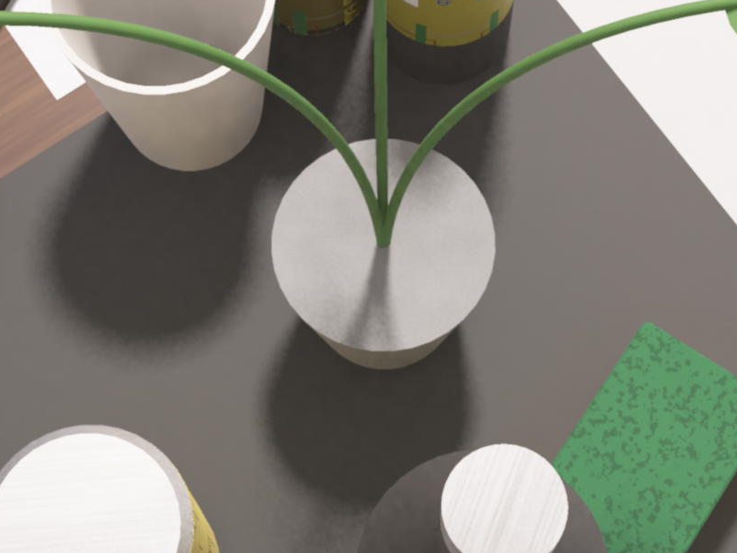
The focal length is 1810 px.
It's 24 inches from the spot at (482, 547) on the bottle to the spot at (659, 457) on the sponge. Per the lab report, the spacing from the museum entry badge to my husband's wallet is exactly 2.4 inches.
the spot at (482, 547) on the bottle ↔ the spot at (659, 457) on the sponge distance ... 24 inches
